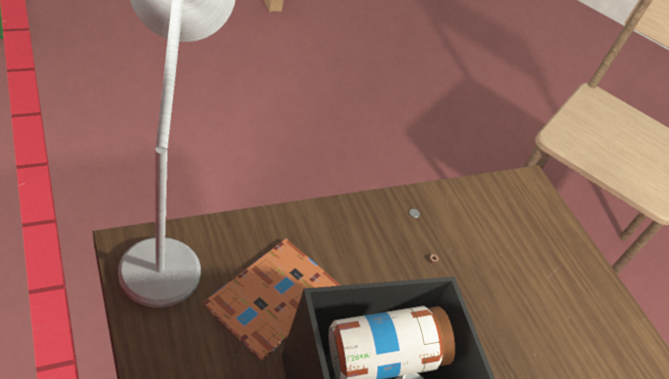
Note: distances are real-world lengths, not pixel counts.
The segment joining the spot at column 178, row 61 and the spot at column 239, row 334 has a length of 181.9 centimetres.
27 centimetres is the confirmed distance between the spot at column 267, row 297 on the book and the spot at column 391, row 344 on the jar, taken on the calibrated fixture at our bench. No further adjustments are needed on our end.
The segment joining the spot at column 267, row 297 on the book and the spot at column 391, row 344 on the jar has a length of 27 centimetres.
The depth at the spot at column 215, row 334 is 91.9 centimetres.
